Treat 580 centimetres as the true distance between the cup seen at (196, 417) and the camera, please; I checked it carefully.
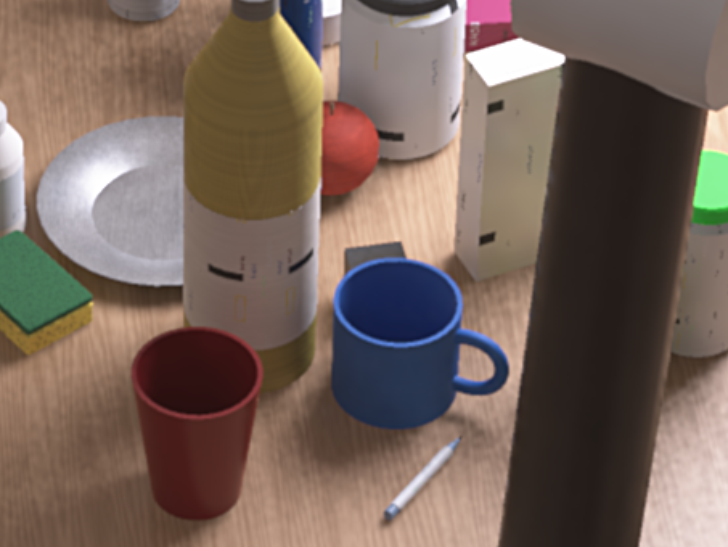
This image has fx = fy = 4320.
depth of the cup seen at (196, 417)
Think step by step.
Distance from the camera = 580.0 cm (from the question)
Answer: 580.0 cm
